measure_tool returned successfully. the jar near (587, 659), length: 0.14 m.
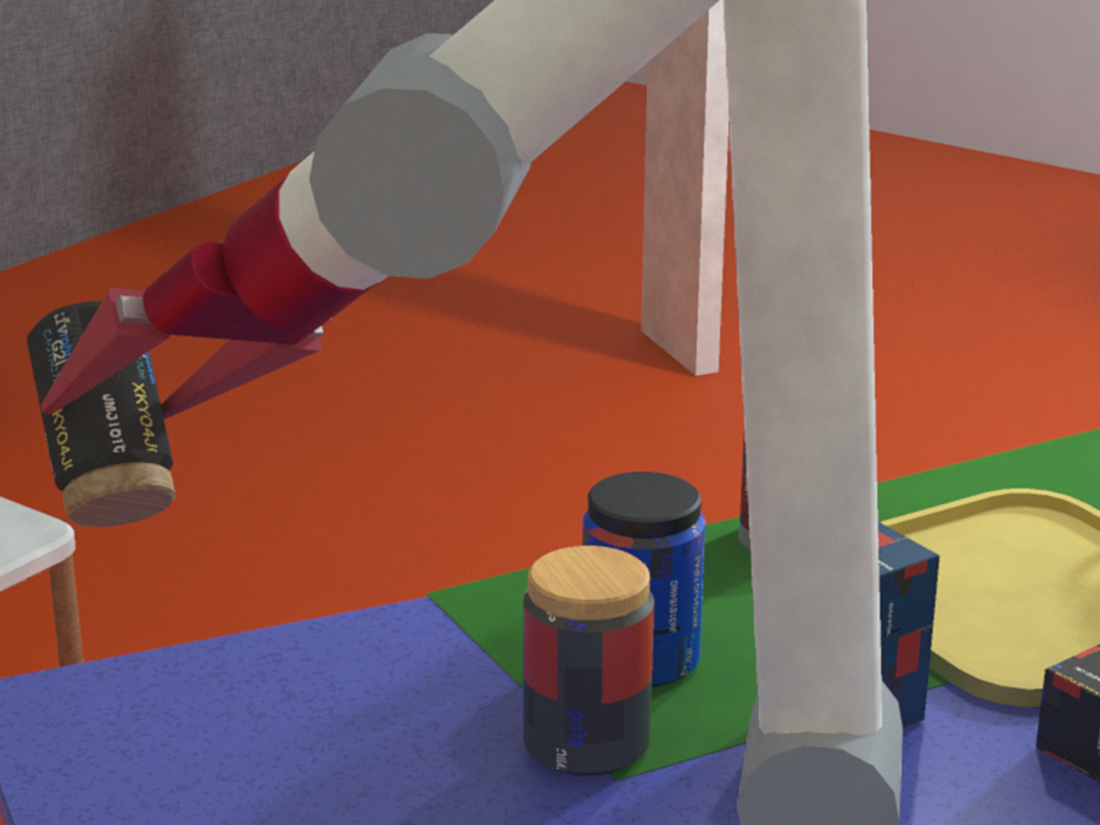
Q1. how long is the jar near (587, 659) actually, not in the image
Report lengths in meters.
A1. 0.14 m.

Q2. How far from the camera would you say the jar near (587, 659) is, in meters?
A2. 1.33 m.

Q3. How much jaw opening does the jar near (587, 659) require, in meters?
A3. 0.08 m.

